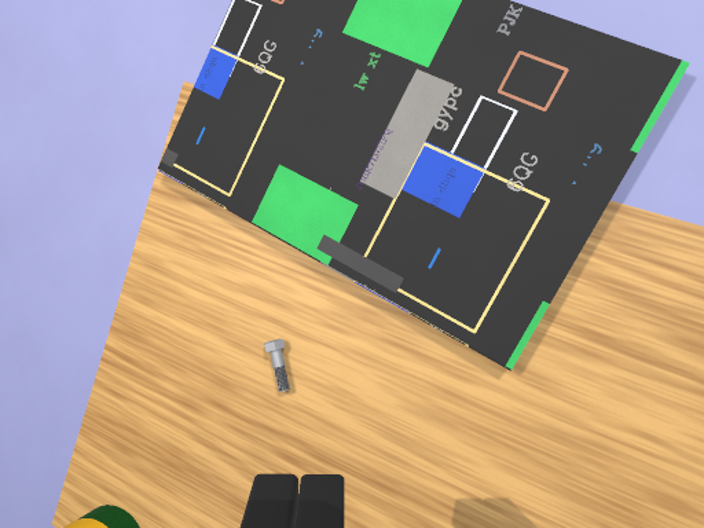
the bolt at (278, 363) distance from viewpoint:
0.228 m
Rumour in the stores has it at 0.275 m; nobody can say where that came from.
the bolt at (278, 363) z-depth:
0.228 m
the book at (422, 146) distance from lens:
0.206 m
